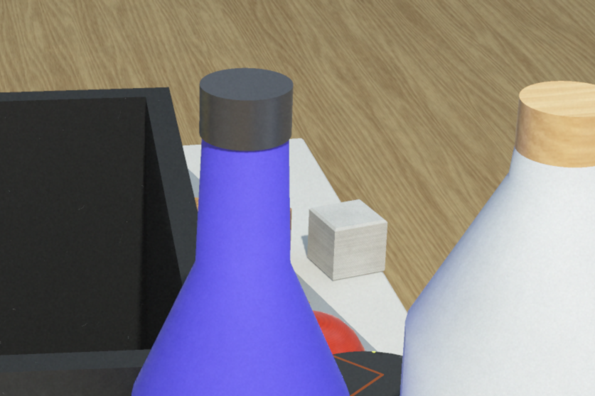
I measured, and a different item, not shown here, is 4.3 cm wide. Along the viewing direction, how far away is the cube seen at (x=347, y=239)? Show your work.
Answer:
Real size ≈ 5.2 cm
Opposite edges: (307, 246), (386, 233)
Apparent size = √((386 − 307)² + (246 − 233)²) = 80 px
Focal length ≈ 1750 px
Depth = focal length × real size / apparent size = 1750 × 5.2 / 80 = 113.8 cm
